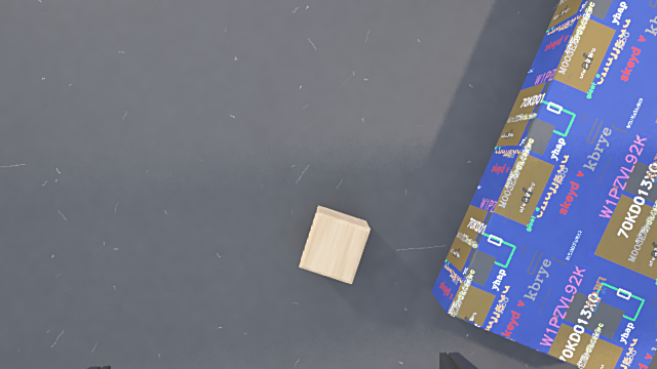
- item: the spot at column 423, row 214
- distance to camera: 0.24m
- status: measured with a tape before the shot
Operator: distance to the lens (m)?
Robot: 0.24m
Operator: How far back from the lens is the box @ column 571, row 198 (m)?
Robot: roughly 0.204m
